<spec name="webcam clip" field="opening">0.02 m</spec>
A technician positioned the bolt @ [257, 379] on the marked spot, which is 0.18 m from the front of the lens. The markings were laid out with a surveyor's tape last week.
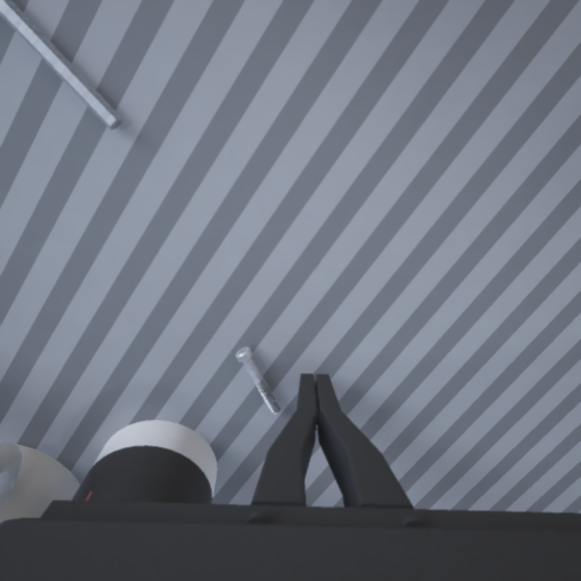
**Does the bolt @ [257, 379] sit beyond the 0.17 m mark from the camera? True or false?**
True.

